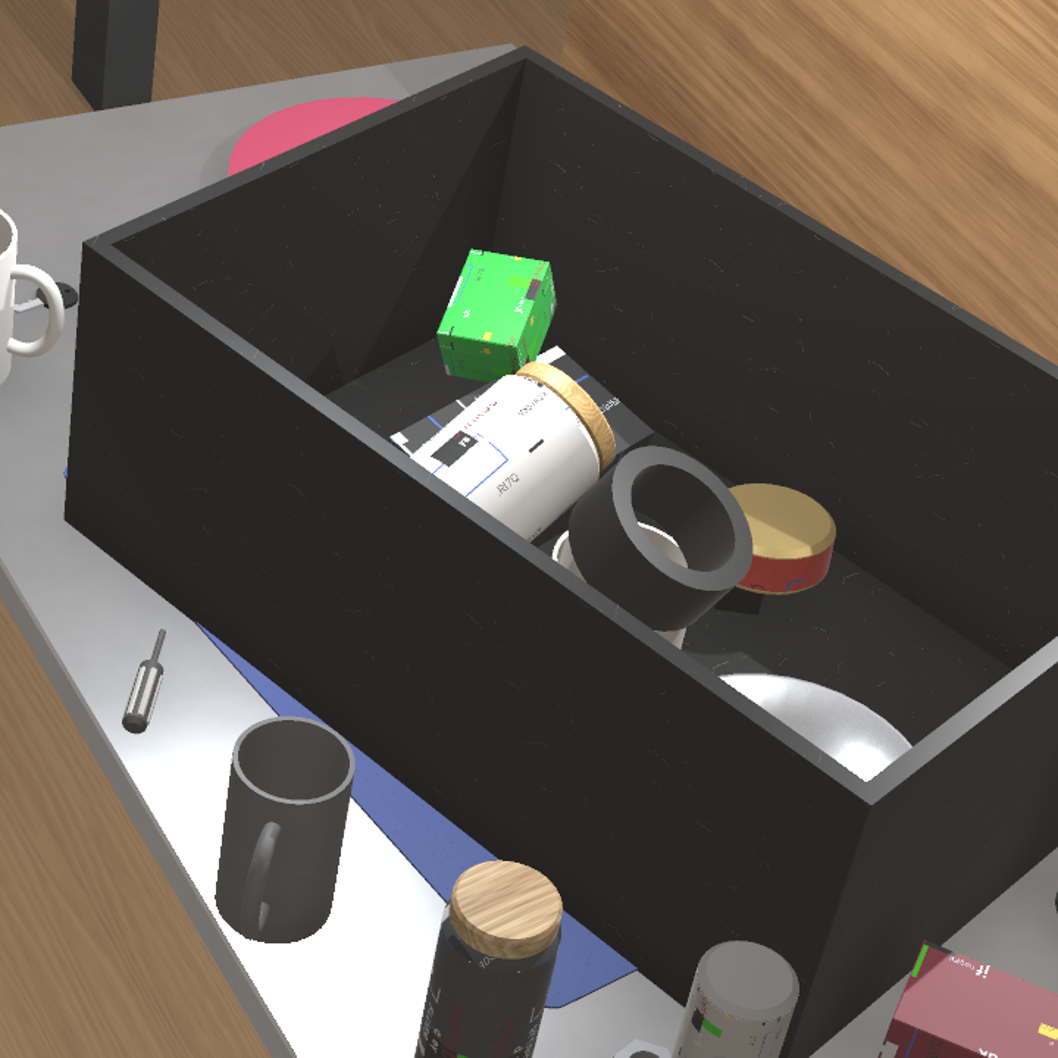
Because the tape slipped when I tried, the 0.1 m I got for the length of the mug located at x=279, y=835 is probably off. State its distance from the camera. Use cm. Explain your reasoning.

Real size ≈ 12.9 cm
Edge pixels: (267, 943), (299, 717)
Size in the image = √((299 - 267)² + (943 - 717)²) = 228 px
Focal length ≈ 2880 px
Distance from the camera = focal length · real size / size in the image = 2880 · 12.9 / 228 = 162.9 cm
